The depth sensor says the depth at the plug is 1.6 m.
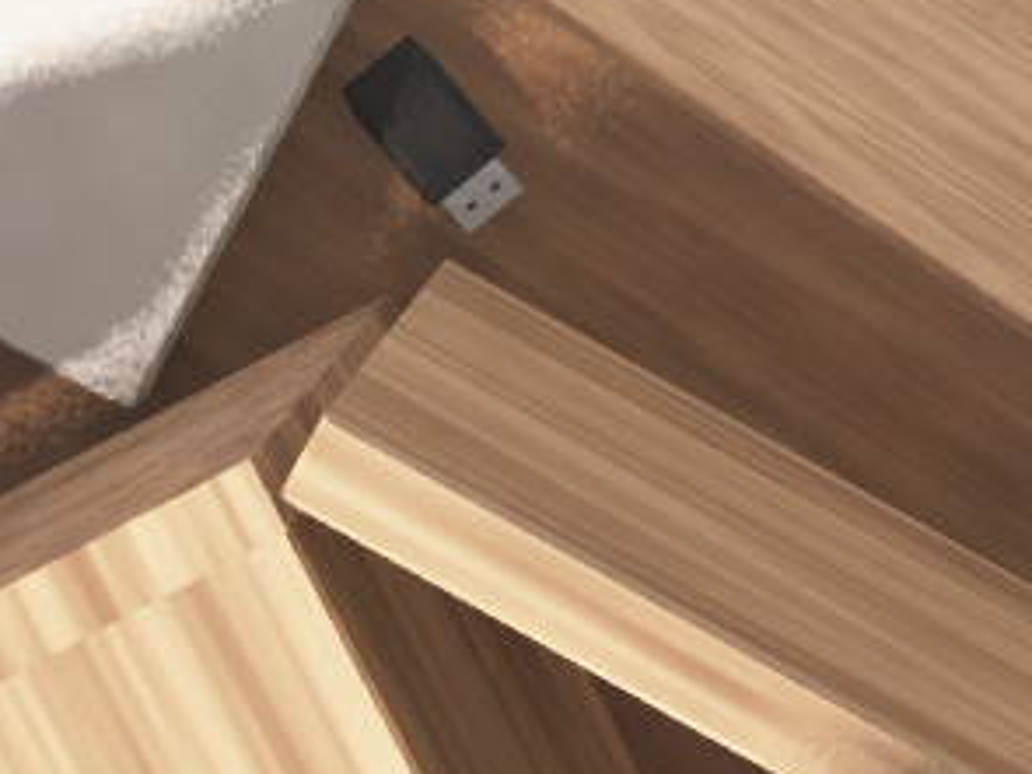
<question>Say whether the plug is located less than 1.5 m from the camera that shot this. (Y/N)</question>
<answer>N</answer>
